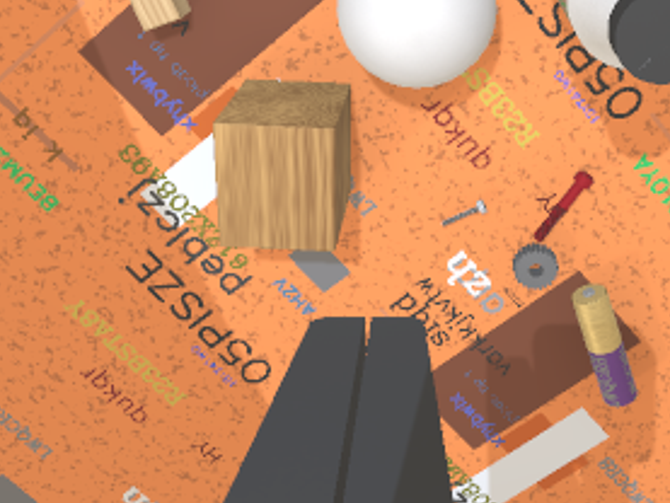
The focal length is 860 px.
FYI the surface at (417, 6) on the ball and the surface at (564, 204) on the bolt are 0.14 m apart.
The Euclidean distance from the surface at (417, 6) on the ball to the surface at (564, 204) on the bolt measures 0.14 m.
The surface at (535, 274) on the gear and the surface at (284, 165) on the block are 0.15 m apart.
